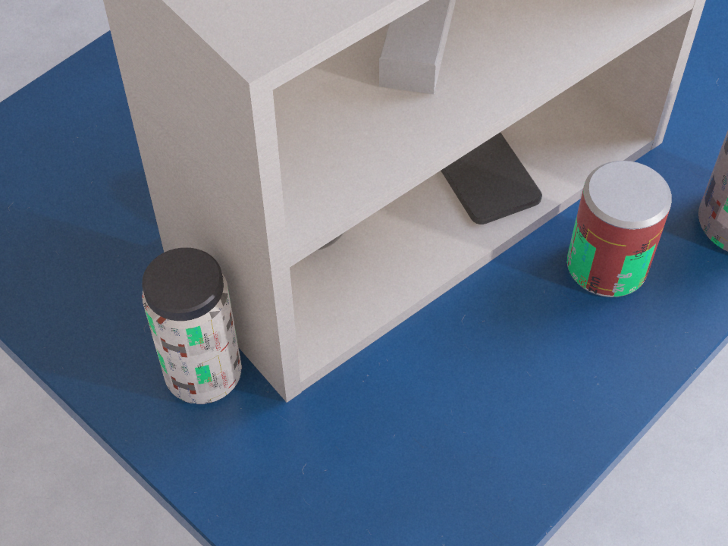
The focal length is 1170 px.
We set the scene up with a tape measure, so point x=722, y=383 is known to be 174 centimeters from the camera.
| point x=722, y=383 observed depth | 174 centimeters |
